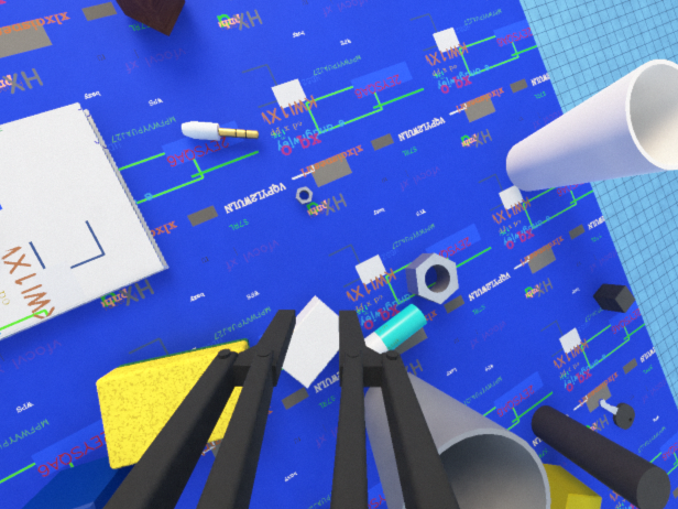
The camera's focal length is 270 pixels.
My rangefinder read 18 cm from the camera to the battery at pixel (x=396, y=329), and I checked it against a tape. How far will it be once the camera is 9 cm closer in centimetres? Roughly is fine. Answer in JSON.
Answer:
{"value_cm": 9}
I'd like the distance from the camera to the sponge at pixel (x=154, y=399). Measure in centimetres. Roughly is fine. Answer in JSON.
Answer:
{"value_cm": 15}
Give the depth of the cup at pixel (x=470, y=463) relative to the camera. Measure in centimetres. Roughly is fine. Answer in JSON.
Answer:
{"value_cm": 16}
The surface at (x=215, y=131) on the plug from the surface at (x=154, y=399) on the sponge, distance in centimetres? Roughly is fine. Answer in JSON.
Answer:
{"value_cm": 16}
